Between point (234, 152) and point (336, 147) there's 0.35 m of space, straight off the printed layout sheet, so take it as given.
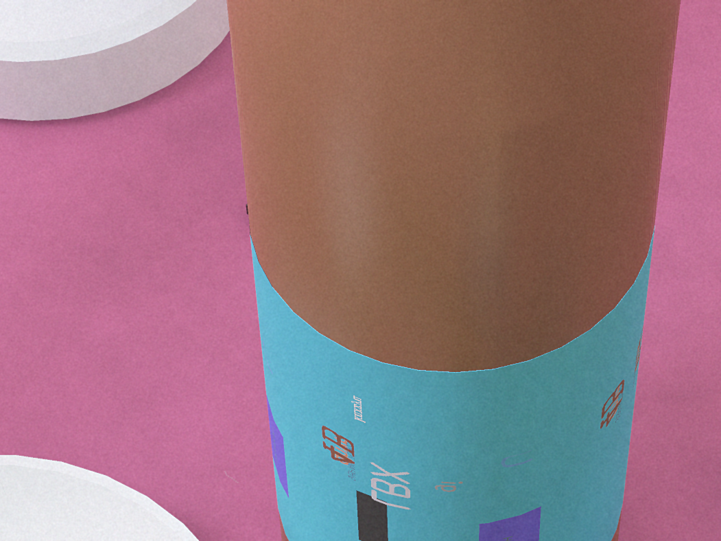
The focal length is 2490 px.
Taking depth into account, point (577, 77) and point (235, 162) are 0.371 m apart.
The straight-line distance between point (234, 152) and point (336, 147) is 0.35 m.
